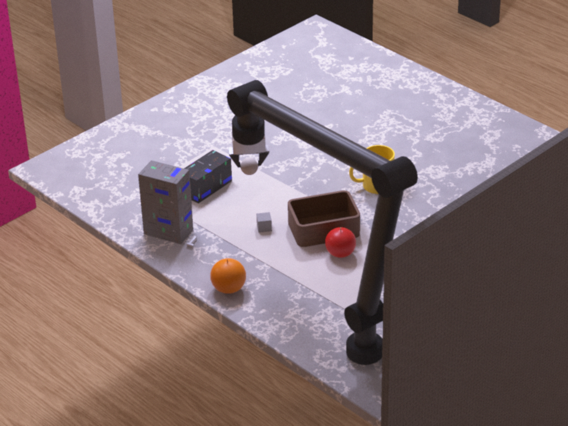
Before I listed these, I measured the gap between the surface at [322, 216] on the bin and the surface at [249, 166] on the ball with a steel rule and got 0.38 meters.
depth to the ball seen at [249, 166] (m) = 3.7
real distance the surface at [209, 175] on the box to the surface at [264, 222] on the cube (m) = 0.22
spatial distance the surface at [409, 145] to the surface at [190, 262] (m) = 0.76
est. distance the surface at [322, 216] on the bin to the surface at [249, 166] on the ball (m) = 0.38
